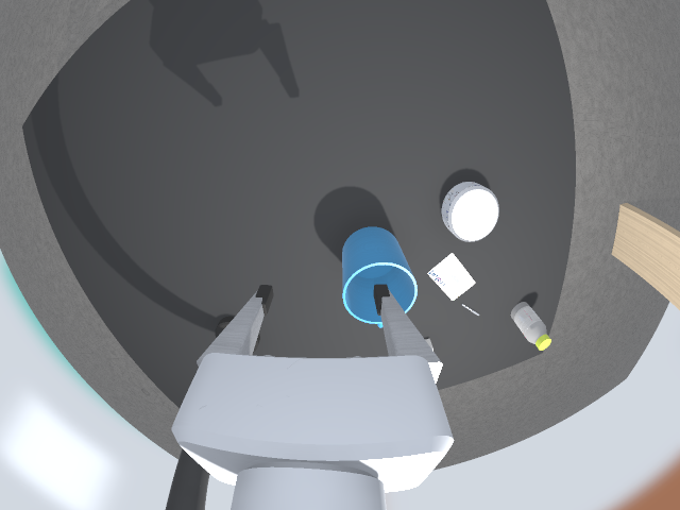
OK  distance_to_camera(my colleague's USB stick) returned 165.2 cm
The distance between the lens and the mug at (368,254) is 30.8 cm.
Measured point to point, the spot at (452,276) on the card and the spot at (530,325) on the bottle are 19.8 cm apart.
